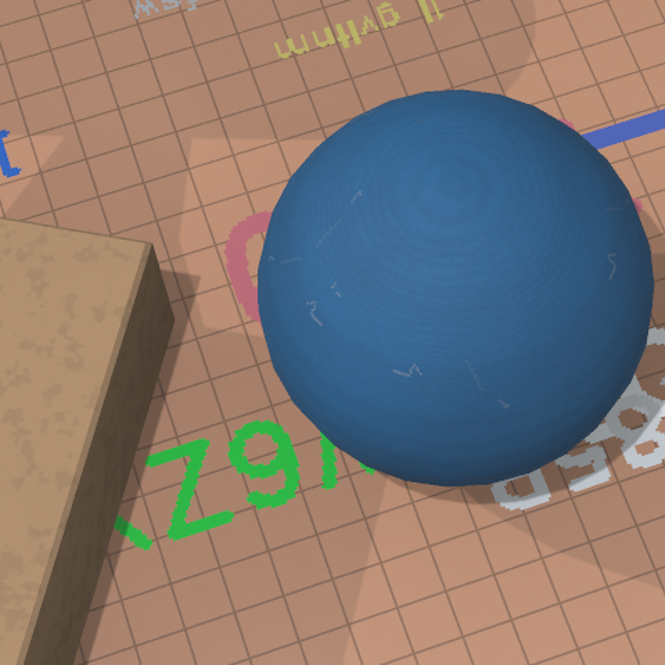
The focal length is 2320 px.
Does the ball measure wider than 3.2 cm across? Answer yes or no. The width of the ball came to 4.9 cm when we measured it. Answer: yes
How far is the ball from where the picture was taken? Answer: approximately 27.1 cm
